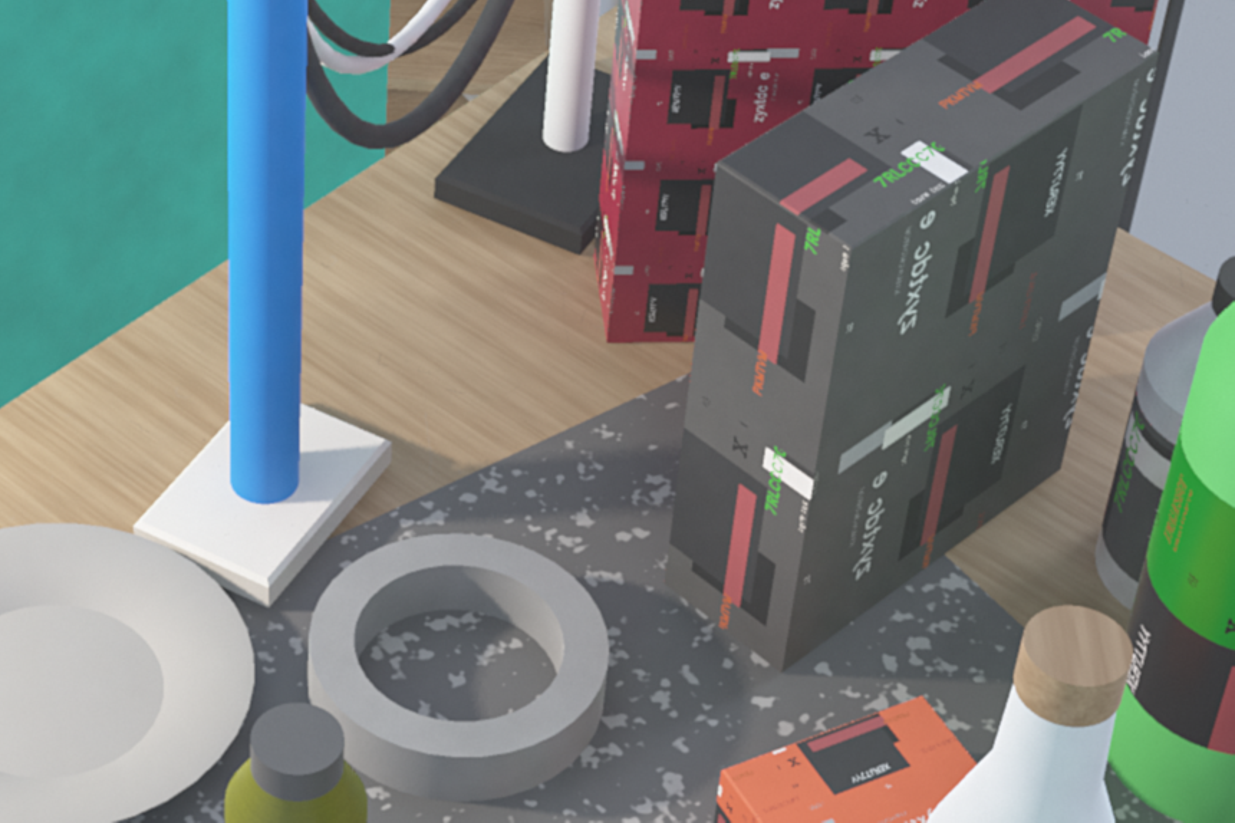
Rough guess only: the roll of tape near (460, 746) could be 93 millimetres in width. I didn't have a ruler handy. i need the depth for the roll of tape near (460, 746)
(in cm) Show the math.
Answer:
Actual span ≈ 10.7 cm
Opposite edges: (309, 667), (606, 667)
Span in the image = 606 − 309 = 297 px
Focal length ≈ 3250 px
Distance from the camera = focal length × actual span ÷ span in the image = 3250 × 10.7 ÷ 297 = 117.1 cm
